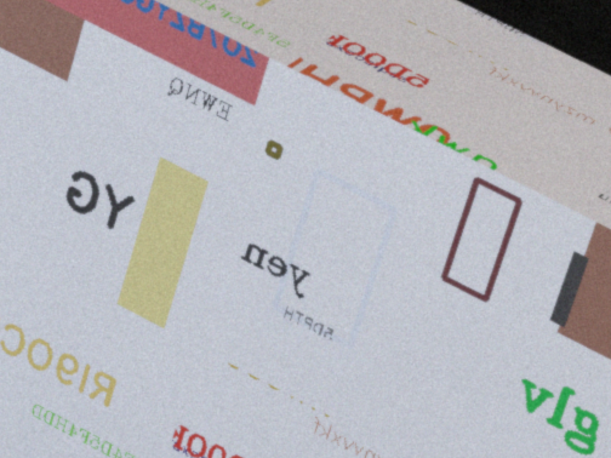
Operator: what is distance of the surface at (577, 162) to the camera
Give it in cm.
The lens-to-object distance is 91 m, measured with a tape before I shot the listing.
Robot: 91 m can't be right. It looks like about 91 centimetres.
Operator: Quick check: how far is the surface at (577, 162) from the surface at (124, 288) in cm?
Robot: Around 10.7 centimetres.
